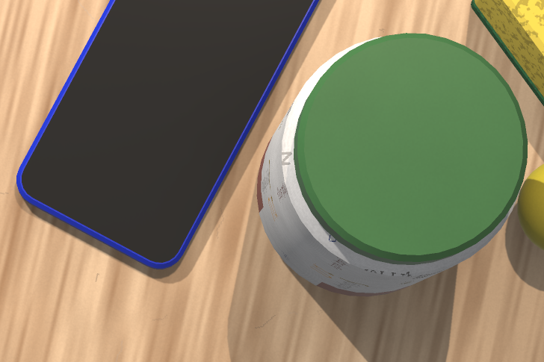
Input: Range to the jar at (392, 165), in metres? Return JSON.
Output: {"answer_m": 0.594}
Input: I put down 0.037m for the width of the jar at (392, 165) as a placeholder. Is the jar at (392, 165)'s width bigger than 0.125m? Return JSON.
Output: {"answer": false}
